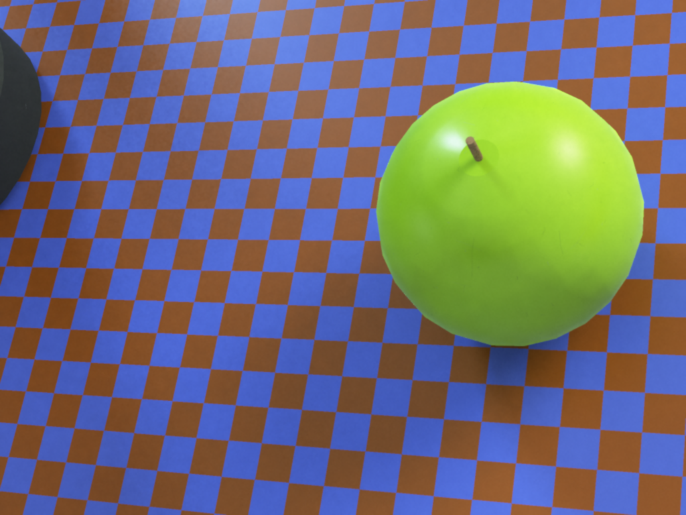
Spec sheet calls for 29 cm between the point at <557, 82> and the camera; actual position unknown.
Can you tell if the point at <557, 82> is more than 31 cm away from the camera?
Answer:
yes
